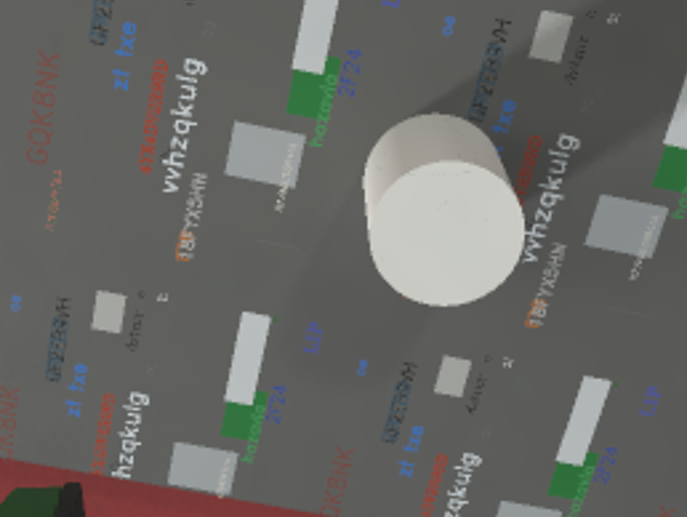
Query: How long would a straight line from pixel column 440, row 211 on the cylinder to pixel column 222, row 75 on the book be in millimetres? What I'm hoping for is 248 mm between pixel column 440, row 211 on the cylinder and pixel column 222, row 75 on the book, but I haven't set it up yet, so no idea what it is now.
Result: 49
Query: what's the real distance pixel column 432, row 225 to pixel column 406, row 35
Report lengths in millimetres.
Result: 37
